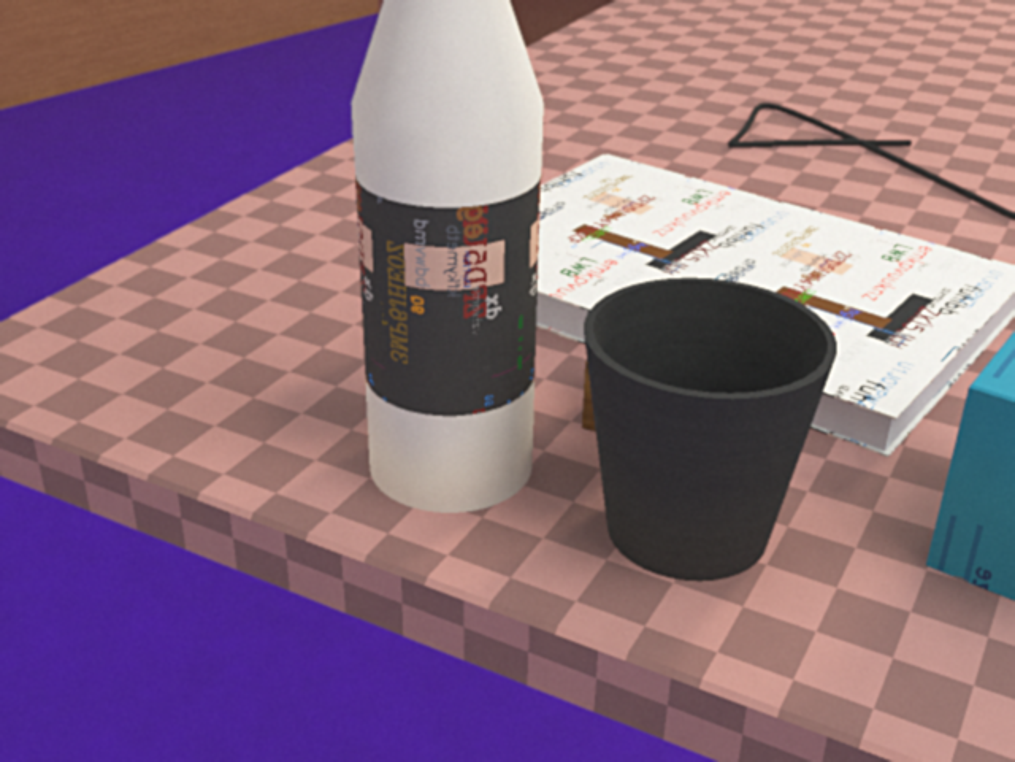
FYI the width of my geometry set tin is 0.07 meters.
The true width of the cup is 0.07 meters.
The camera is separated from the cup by 0.37 meters.
